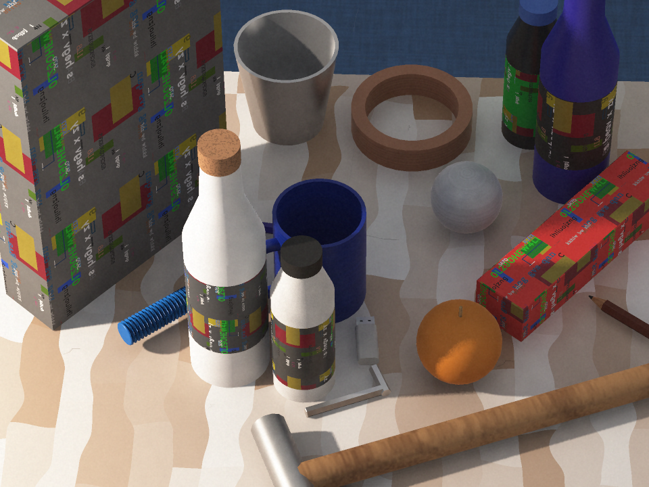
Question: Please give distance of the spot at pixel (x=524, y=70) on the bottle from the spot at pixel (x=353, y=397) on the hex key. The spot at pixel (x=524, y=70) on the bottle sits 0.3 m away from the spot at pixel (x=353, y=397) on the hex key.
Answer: 0.3 m.

